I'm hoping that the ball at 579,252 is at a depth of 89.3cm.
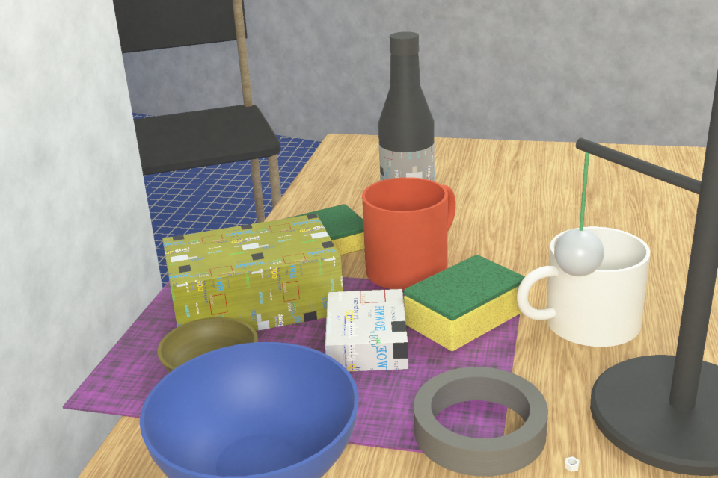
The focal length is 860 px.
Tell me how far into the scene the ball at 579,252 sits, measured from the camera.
69cm

